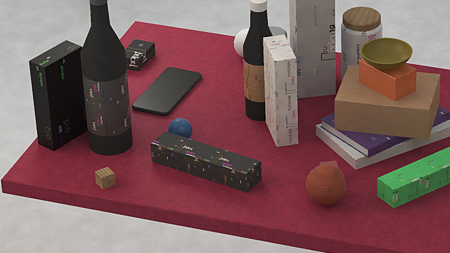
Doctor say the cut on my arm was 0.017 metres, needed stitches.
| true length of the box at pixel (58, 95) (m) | 0.18 |
